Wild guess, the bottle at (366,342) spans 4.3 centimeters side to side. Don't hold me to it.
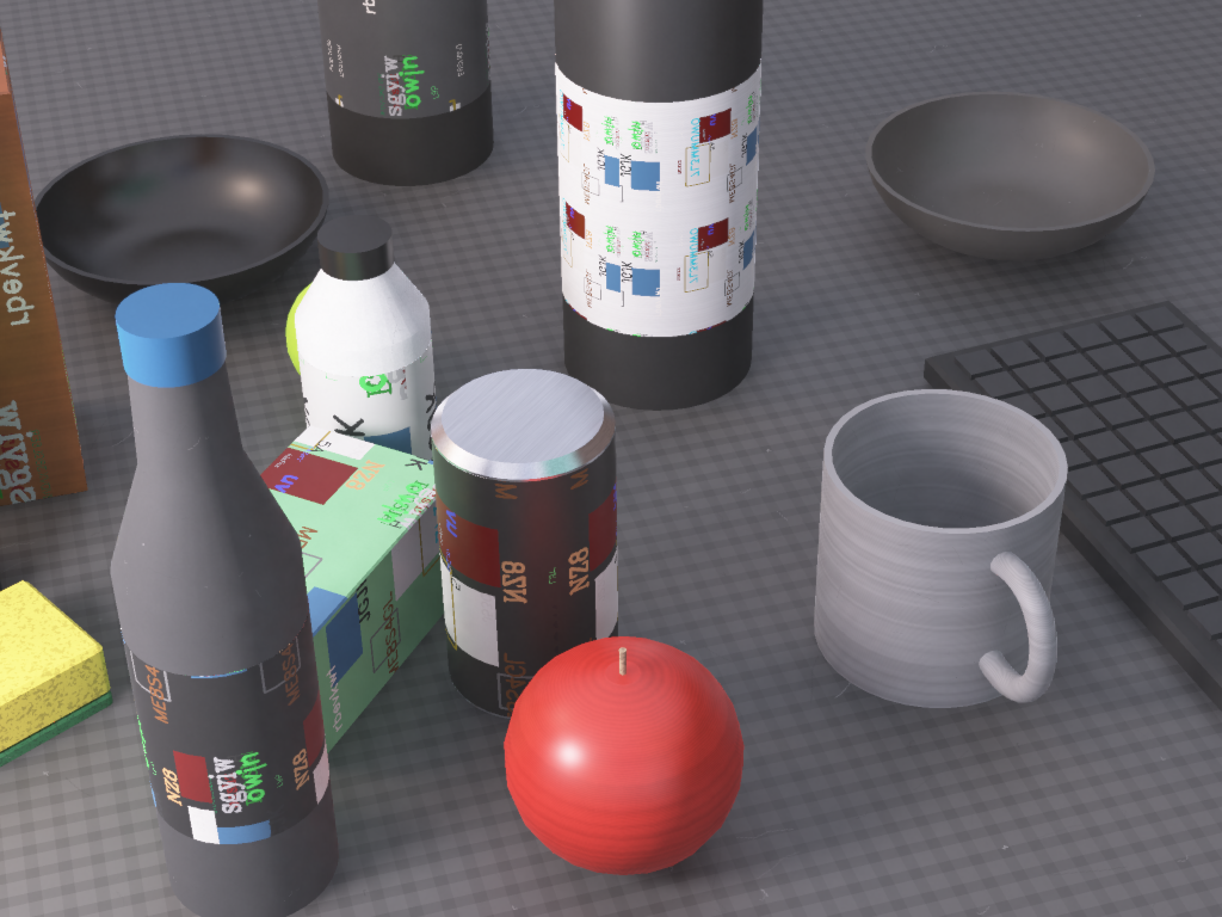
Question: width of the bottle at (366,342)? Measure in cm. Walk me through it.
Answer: Distance ~ 89.3 cm
Opposite edges: (297, 344), (431, 334)
Size in the image = sqrt((431 - 297)**2 + (344 - 334)**2) = 134 px
Focal length ~ 2190 px
Actual size = distance * size in the image / focal length = 89.3 * 134 / 2190 = 5.5 cm
